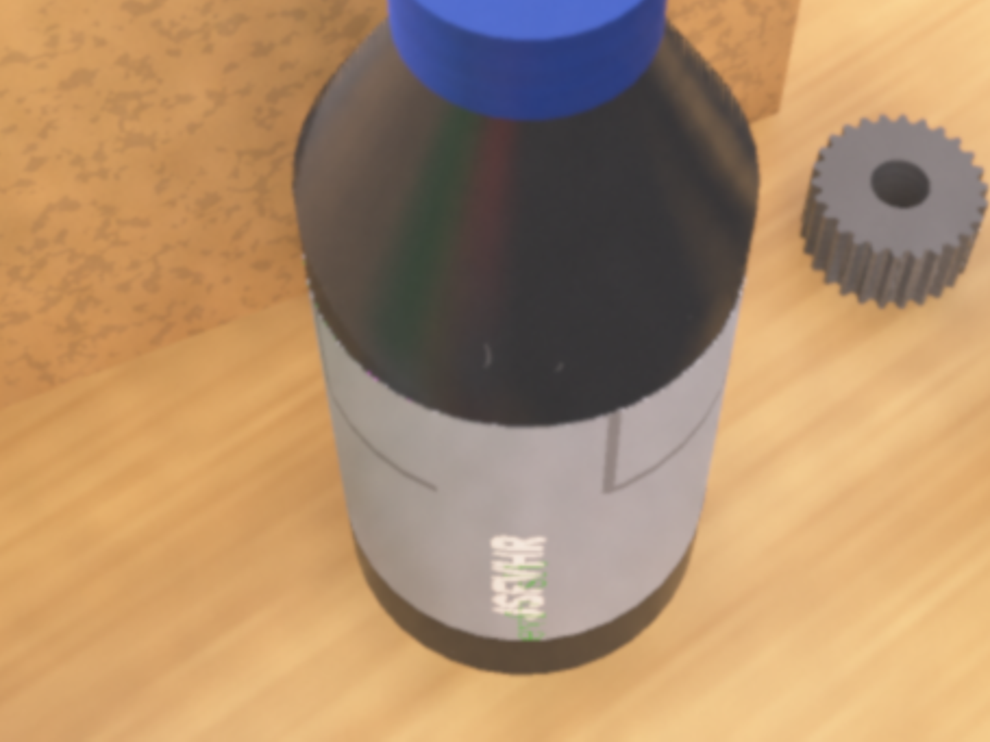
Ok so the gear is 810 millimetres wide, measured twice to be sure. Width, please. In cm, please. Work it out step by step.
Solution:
810 millimetres can't be right, so I'll go by the picture.
Distance from the camera ≈ 31.9 cm
Endpoints: (809, 192), (977, 230)
Size in pixels = √((977 - 809)² + (230 - 192)²) = 172 px
Focal length ≈ 1840 px
Real size = distance from the camera · size in pixels / focal length = 31.9 · 172 / 1840 = 3.0 cm
